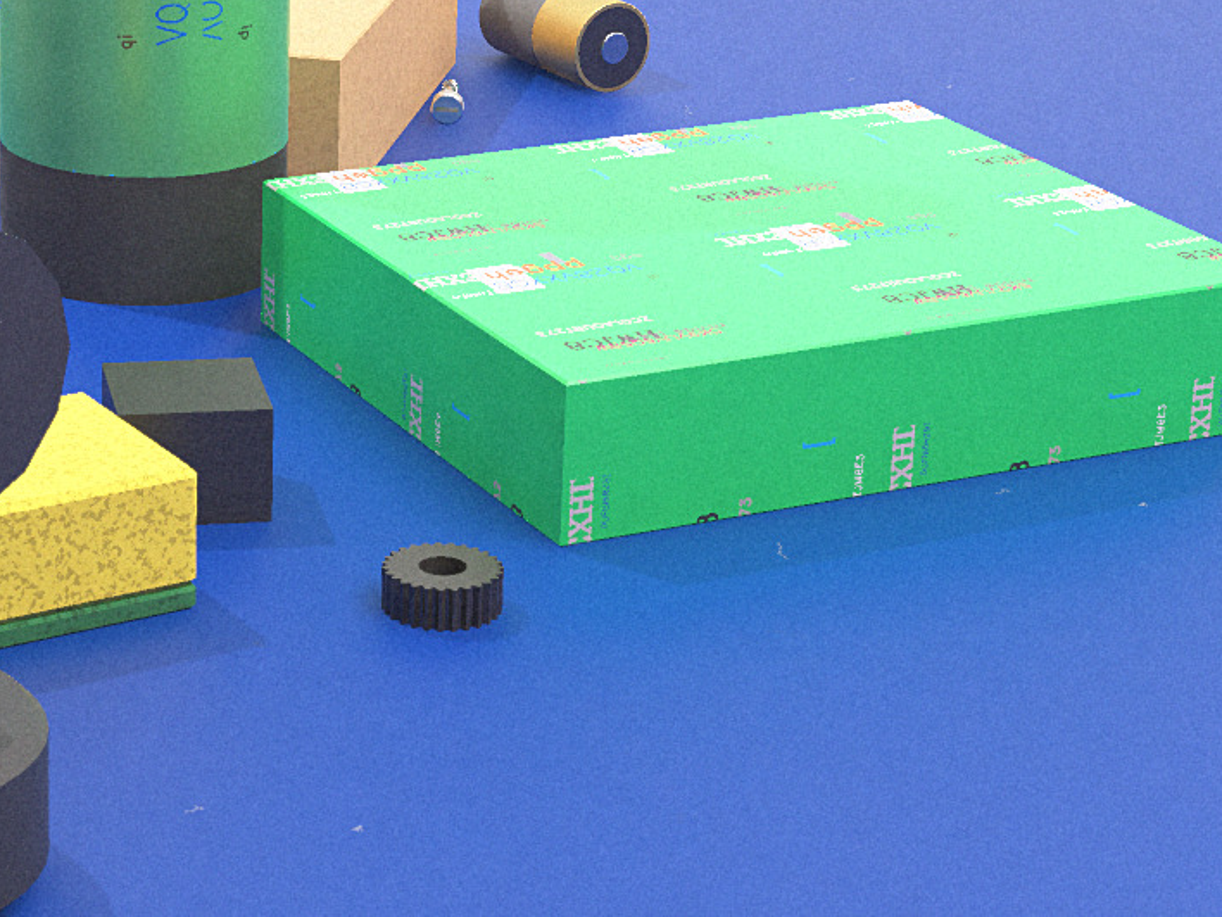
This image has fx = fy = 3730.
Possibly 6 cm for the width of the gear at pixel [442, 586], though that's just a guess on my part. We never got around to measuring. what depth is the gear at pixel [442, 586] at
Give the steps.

Physical size: about 2.9 cm
Opposite edges: (382, 587), (503, 587)
Size in the image = 503 - 382 = 121 px
Depth = focal length * physical size / size in the image = 3730 * 2.9 / 121 = 89.4 cm
